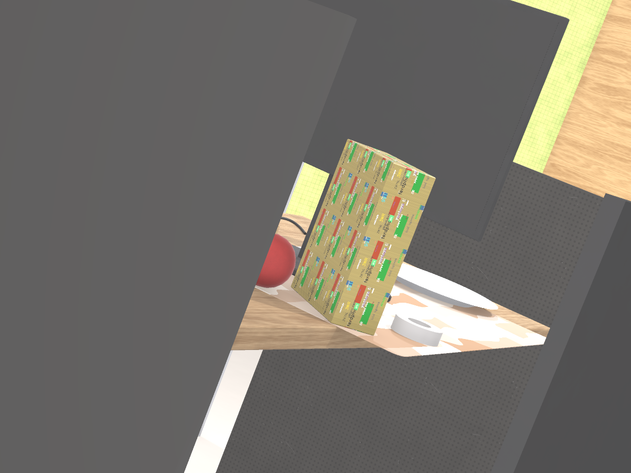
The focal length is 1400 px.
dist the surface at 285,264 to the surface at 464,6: 0.46 m.
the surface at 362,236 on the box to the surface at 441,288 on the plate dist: 0.69 m.
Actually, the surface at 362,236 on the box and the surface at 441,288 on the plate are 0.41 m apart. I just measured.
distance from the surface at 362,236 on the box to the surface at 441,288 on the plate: 0.41 m.
